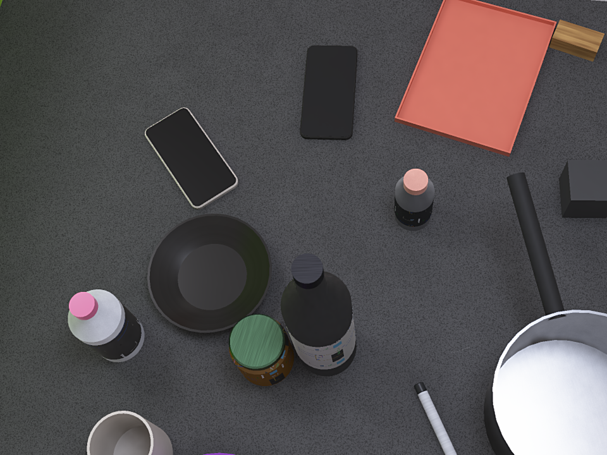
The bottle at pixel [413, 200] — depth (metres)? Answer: around 1.02 m
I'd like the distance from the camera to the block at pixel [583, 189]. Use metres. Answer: around 1.04 m
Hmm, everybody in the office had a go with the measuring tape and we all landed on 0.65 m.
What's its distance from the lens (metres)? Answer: 0.65 m
